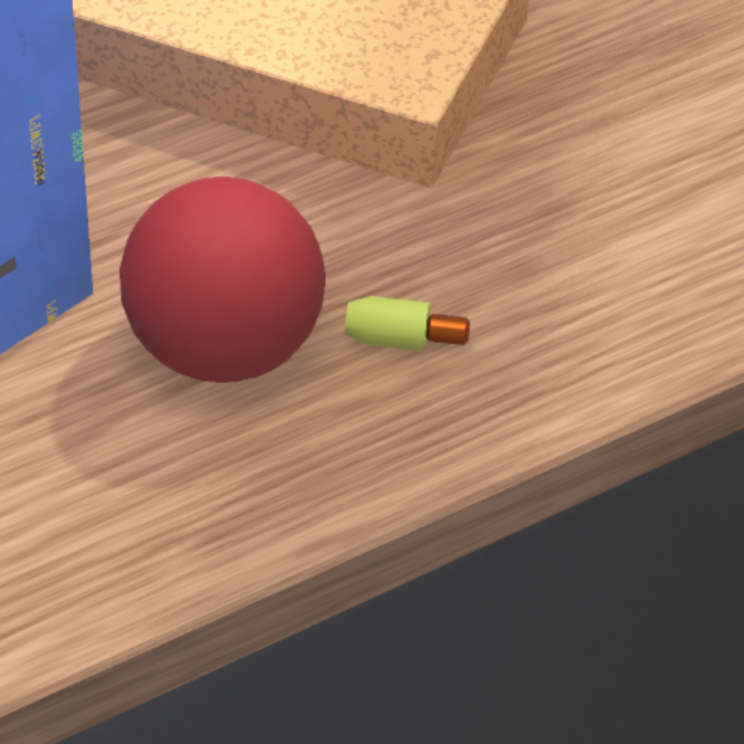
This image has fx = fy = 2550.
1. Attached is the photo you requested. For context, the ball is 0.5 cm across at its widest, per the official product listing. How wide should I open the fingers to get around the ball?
About 6.4 cm, going by the photo. Is 0.5 cm a typo?
